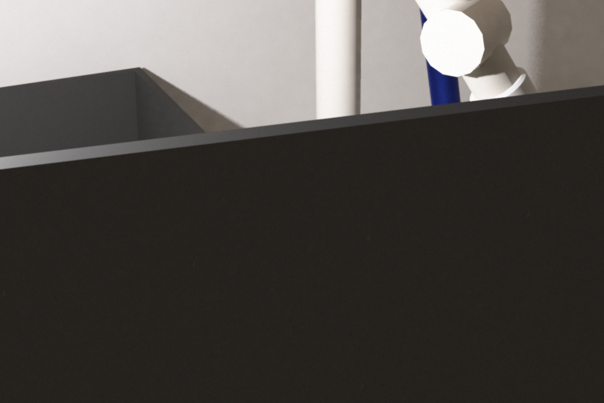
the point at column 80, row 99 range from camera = 75 in
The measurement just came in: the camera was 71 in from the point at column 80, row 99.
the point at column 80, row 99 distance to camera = 71 in
